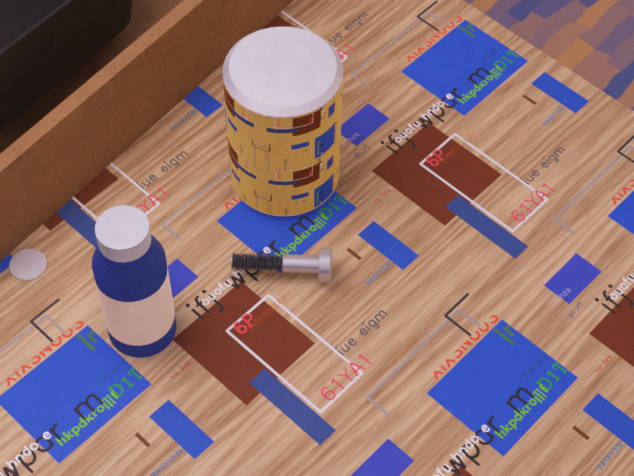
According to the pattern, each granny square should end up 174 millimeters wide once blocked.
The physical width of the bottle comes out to 41 millimeters.
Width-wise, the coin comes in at 24 millimeters.
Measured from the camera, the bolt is 804 millimeters away.
